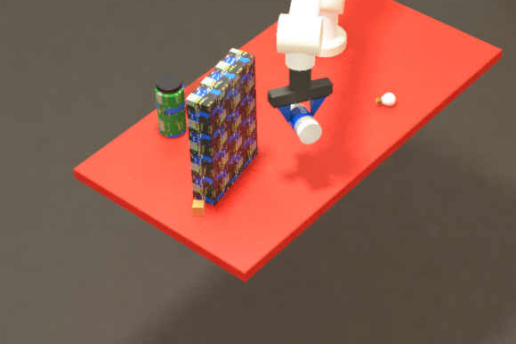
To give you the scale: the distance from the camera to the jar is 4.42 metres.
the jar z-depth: 4.42 metres
